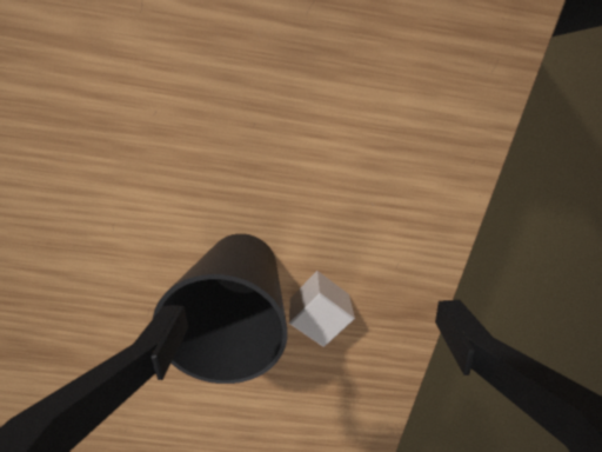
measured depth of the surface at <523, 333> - 1095 mm
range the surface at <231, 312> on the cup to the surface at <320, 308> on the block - 72 mm
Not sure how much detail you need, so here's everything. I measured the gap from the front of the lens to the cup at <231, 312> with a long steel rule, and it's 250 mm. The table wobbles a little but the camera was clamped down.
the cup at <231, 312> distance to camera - 250 mm
